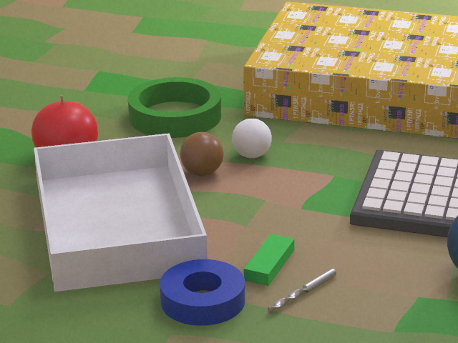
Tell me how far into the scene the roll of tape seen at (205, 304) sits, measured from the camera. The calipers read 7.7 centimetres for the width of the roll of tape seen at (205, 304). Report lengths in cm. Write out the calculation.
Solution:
Physical span ≈ 7.7 cm, as given
Opposite edges: (160, 292), (244, 292)
Span in pixels = 244 - 160 = 84 px
Focal length ≈ 1310 px
Depth = focal length * physical span / span in pixels = 1310 * 7.7 / 84 = 120.1 cm
